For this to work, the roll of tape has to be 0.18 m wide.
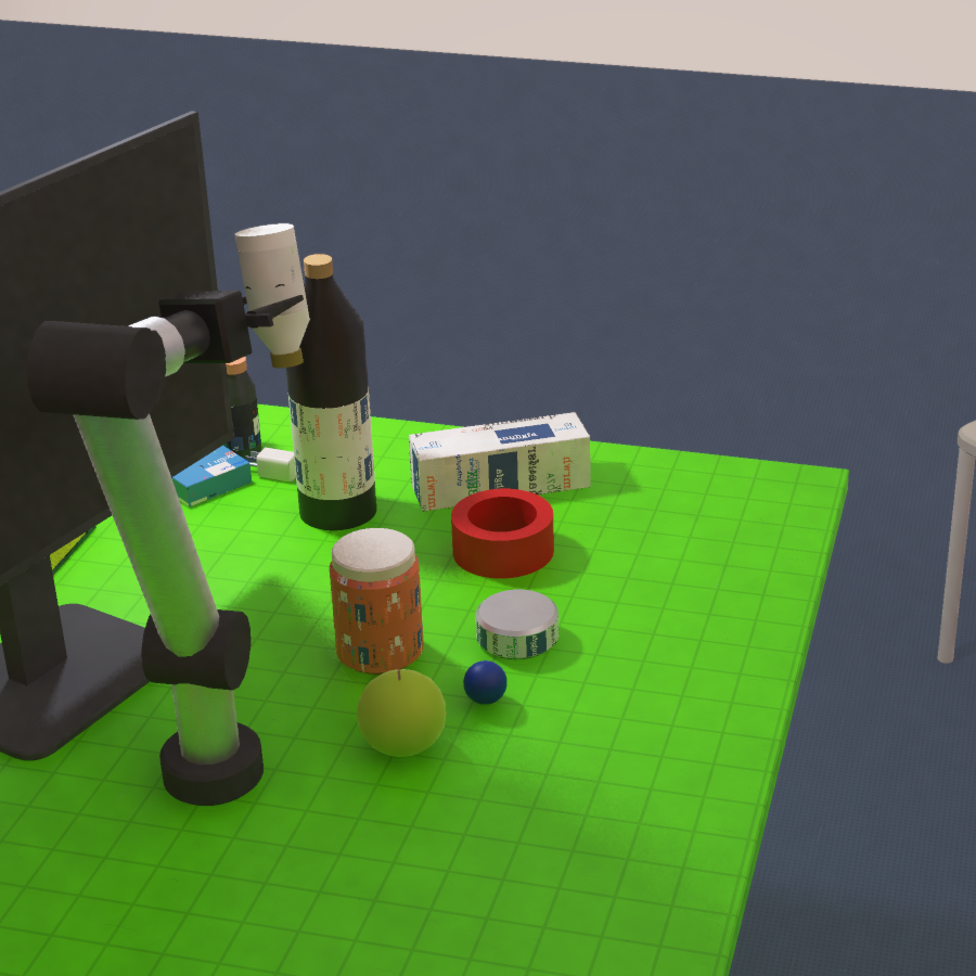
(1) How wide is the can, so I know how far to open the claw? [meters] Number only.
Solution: 0.08
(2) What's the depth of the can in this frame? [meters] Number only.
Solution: 1.93
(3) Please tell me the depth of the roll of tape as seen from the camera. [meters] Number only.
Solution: 2.06
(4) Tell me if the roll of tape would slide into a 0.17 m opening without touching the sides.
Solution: yep
